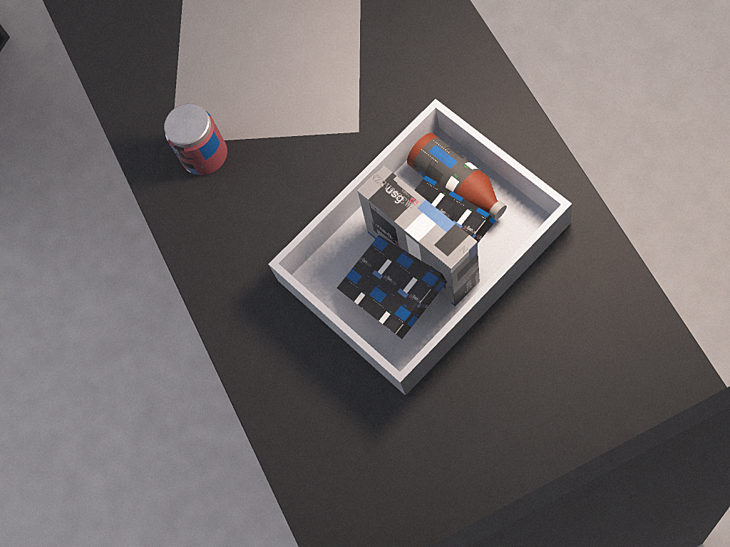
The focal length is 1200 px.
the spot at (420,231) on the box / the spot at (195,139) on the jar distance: 0.44 m
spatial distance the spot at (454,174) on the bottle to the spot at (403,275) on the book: 0.2 m
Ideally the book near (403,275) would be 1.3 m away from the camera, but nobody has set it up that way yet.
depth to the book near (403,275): 1.91 m
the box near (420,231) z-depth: 1.84 m
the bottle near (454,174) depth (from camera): 1.97 m
